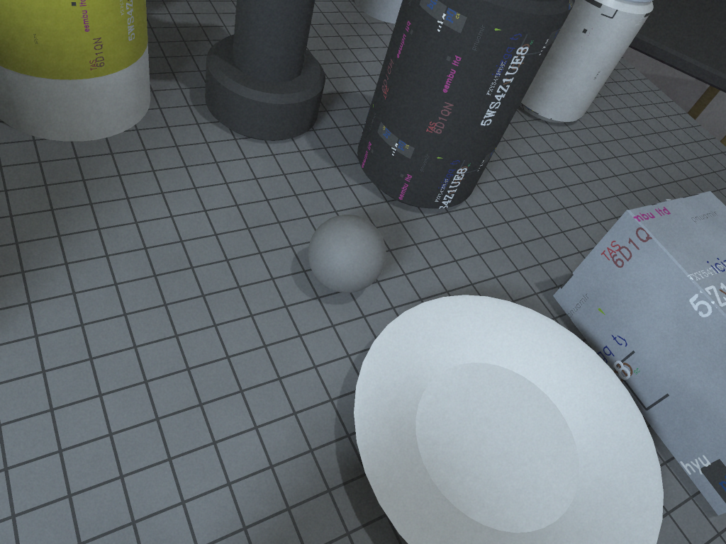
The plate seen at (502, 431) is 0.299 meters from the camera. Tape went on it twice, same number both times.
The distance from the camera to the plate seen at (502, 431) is 0.299 meters.
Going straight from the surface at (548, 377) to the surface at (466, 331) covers 0.054 meters.
